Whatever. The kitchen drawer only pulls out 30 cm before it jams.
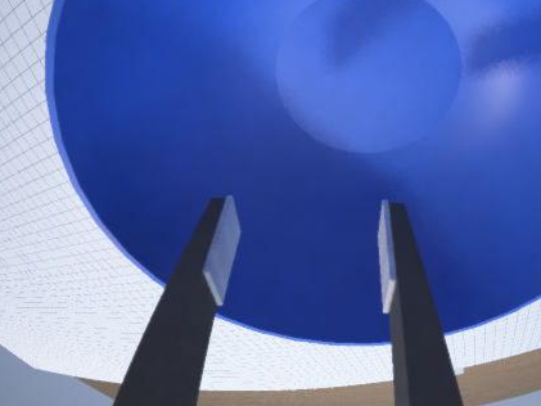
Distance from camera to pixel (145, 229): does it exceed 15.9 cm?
No.
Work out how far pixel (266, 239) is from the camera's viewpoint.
Around 16.5 cm.
